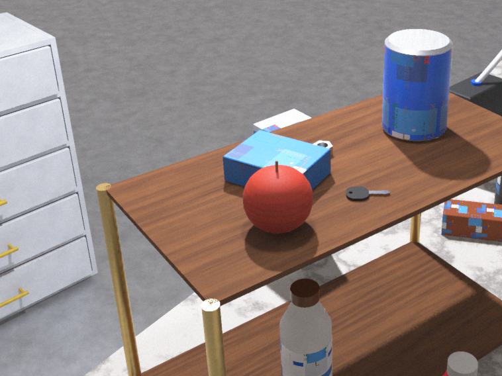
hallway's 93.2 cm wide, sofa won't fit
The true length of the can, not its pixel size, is 12.4 cm.
